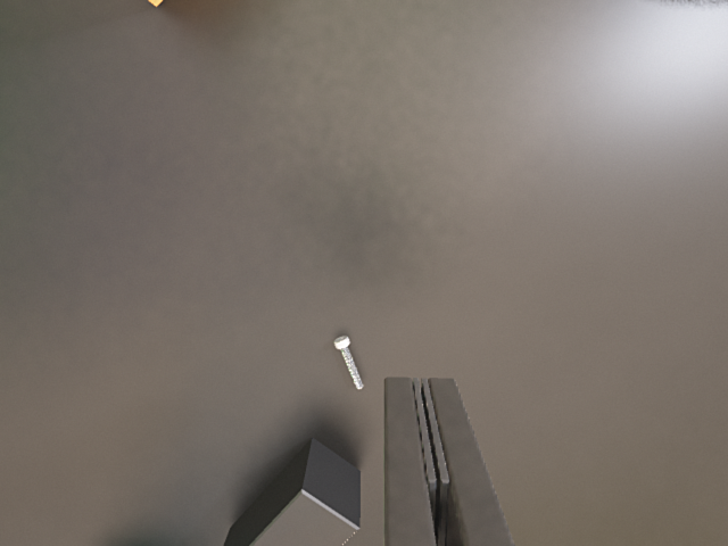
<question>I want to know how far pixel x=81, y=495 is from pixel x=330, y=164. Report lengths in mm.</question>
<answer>236 millimetres or so.</answer>
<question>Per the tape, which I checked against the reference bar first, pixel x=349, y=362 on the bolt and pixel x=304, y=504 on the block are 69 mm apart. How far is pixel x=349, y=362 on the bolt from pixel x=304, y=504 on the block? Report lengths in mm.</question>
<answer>I get 69 millimetres.</answer>
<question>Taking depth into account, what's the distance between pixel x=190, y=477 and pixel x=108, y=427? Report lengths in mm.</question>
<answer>It comes to 54 millimetres.</answer>
